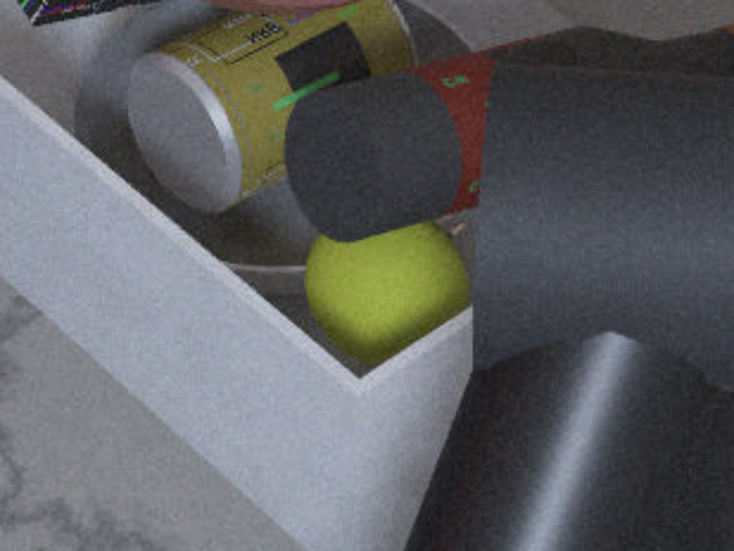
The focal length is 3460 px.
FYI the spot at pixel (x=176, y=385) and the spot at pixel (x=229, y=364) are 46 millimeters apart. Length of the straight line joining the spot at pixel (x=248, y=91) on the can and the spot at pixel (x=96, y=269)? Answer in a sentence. It comes to 85 millimeters.
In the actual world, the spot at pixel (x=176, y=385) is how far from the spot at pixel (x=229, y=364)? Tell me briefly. 46 millimeters
